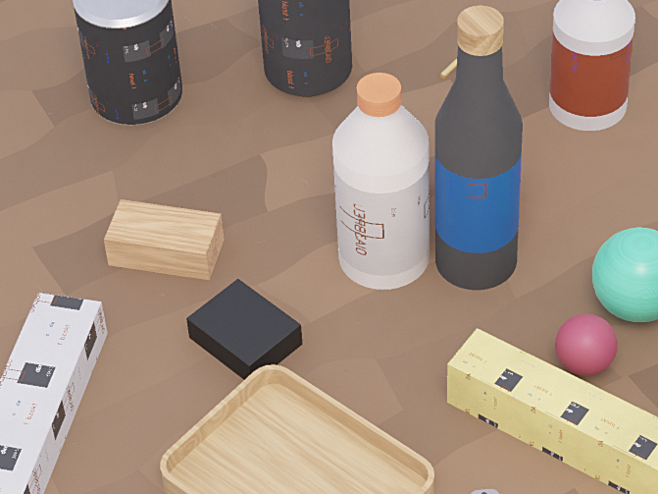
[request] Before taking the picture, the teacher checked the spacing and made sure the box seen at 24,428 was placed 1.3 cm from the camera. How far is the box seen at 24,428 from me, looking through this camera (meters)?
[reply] 1.3 cm can't be right. It looks like about 1.3 m.
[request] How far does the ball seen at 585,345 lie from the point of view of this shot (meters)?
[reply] Around 1.3 m
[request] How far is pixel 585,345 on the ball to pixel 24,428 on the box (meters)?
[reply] Around 0.4 m
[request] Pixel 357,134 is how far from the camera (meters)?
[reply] Around 1.4 m
